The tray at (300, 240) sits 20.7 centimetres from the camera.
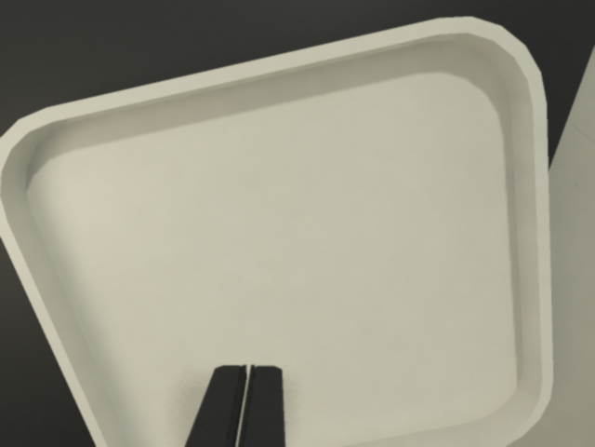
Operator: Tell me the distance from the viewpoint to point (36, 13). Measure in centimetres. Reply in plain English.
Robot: The depth is 17.7 centimetres.
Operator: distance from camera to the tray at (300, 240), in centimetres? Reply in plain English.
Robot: It's 20.7 centimetres away.
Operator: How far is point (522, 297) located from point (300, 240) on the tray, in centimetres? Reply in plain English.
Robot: Straight line: 13.3 centimetres.
